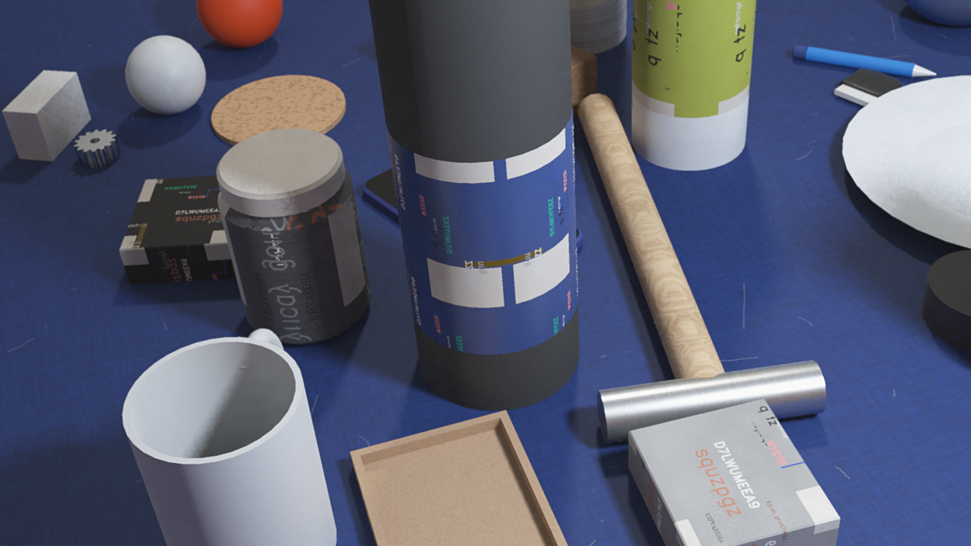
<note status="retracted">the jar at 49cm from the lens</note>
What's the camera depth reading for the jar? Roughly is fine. 63cm
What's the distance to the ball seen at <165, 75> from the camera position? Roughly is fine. 86cm
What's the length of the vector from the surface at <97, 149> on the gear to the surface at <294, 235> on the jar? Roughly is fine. 28cm
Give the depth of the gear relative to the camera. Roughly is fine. 84cm
